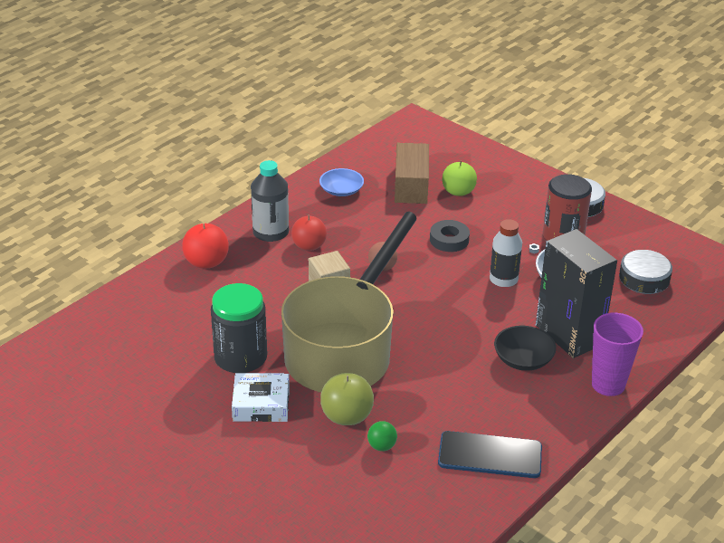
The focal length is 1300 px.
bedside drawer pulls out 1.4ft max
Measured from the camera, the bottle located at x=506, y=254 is 7ft away.
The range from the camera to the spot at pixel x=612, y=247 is 7.5ft.
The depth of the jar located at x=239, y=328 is 6.4ft.
